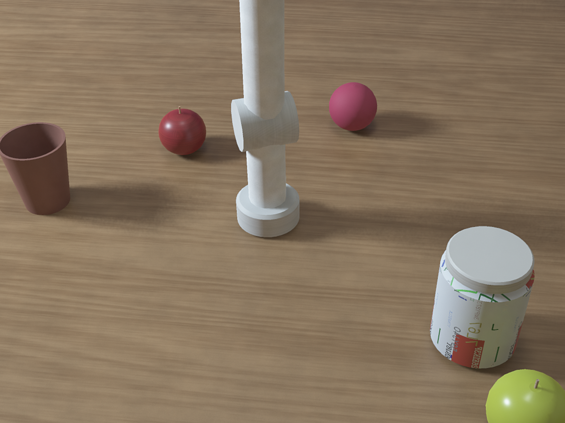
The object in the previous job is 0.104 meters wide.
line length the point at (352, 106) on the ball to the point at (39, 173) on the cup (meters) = 0.413
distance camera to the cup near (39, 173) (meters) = 0.905
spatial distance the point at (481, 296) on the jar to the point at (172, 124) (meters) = 0.489
